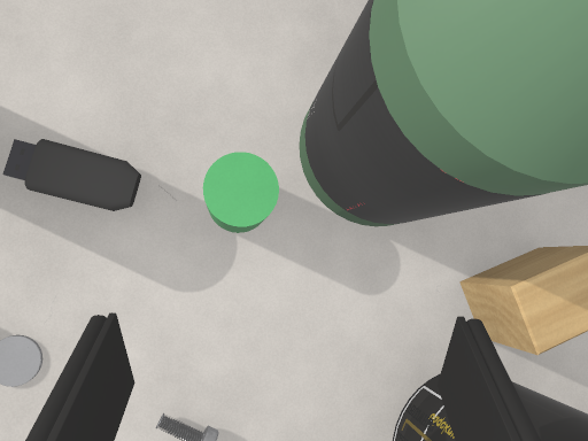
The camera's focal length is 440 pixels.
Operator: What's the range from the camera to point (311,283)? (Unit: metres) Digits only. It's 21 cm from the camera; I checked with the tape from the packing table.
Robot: 0.21
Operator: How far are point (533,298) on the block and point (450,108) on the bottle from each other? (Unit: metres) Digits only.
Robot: 0.125
